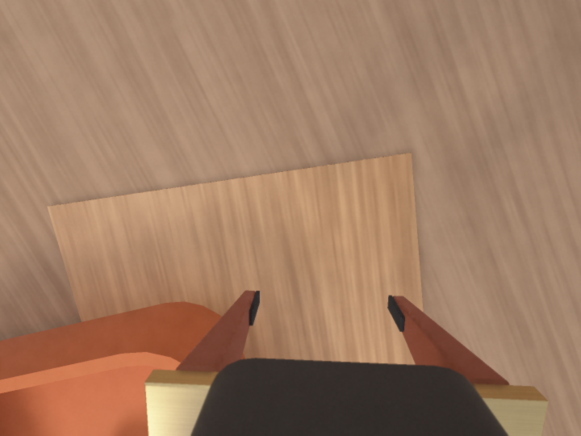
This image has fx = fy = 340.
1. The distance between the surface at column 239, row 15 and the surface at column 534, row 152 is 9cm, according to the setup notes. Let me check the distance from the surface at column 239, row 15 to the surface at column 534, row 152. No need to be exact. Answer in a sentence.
I get 9cm.
